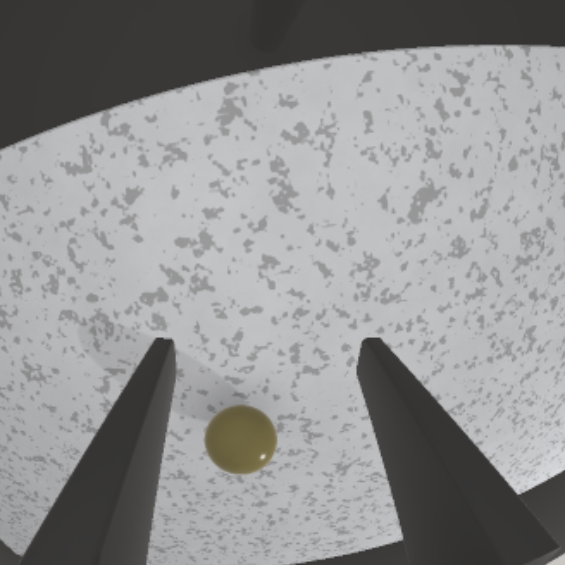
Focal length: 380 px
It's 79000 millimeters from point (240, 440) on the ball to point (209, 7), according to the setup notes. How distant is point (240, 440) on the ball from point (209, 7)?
About 907 millimeters, going by the photo. Is 79000 millimeters a typo?

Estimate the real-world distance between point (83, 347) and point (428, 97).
365 millimeters.

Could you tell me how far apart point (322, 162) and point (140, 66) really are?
757 millimeters.

